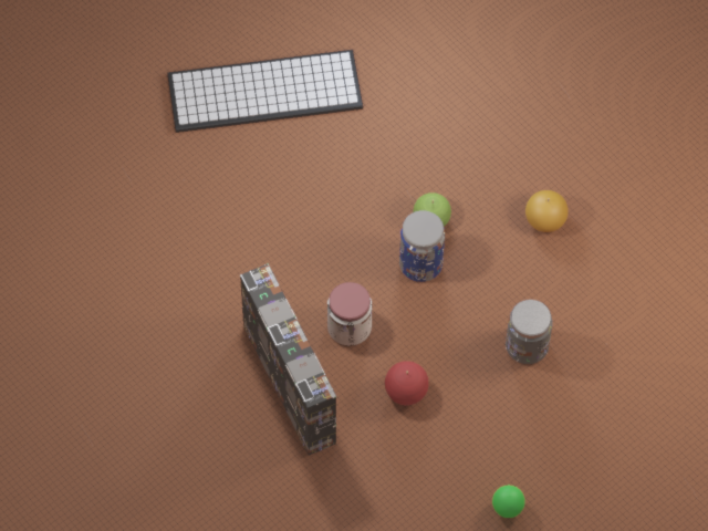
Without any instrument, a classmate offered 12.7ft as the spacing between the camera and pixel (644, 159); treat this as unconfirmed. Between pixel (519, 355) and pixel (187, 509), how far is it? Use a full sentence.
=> Taking depth into account, pixel (187, 509) and pixel (519, 355) are 2.1ft apart.
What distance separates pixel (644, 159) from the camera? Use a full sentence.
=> The distance from the camera to pixel (644, 159) is 16.6ft.
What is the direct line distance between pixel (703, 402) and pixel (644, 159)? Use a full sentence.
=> The direct distance between pixel (703, 402) and pixel (644, 159) works out to 1.7ft.
